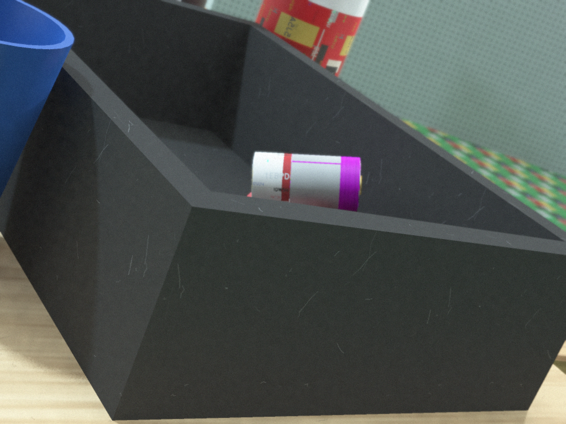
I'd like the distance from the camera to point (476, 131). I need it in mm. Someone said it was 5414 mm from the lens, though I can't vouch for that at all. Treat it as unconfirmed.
4194 mm.
